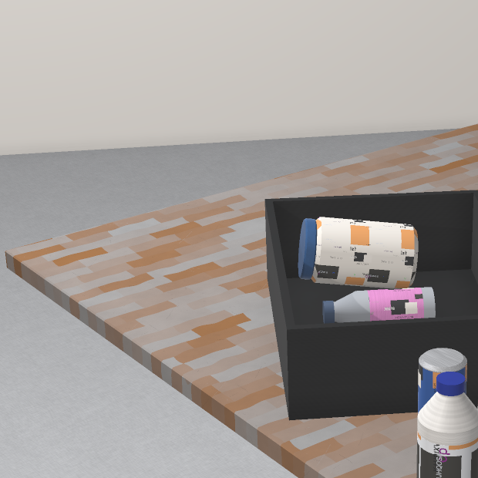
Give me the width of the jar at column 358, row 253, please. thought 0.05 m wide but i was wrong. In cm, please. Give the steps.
Depth ~ 202.2 cm
Edges: (355, 285), (361, 220)
Apparent size = sqrt((361 - 355)**2 + (285 - 220)**2) = 65 px
Focal length ~ 1560 px
Actual size = depth * apparent size / focal length = 202.2 * 65 / 1560 = 8.4 cm
